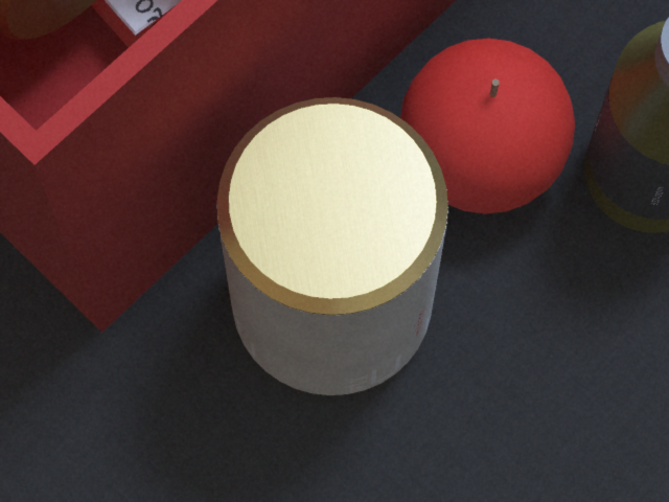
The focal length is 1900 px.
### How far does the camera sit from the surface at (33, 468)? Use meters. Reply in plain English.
About 0.688 m from the camera.

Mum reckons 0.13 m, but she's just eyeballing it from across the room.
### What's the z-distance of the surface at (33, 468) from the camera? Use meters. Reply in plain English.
0.688 m or so.

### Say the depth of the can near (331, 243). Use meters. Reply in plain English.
0.6 m from the camera.

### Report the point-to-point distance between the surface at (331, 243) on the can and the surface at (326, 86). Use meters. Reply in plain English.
~0.116 m

